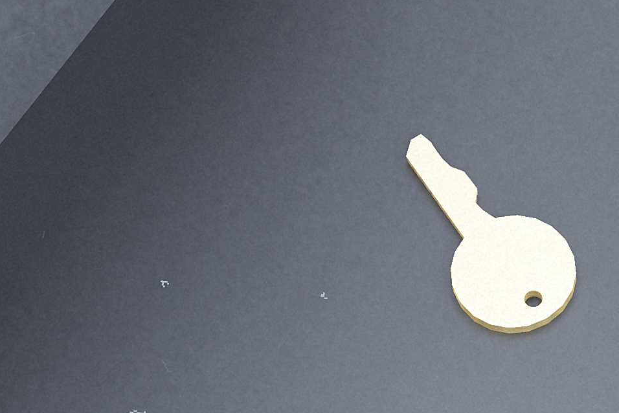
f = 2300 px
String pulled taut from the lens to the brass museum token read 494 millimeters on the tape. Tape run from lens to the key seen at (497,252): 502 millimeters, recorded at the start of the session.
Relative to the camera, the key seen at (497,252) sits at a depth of 502 millimeters.
